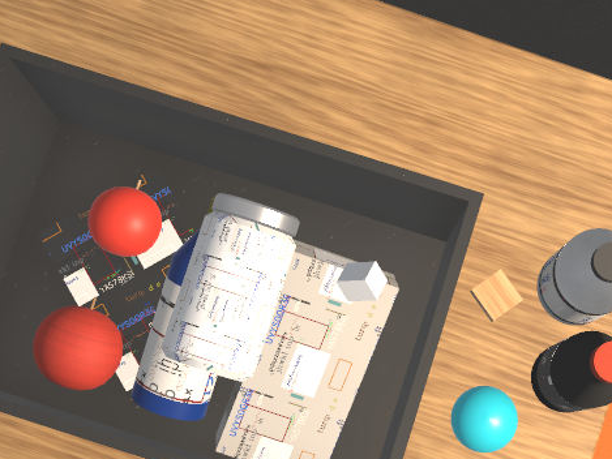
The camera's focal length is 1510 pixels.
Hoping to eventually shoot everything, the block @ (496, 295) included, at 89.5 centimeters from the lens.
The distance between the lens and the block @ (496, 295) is 131.4 centimeters.
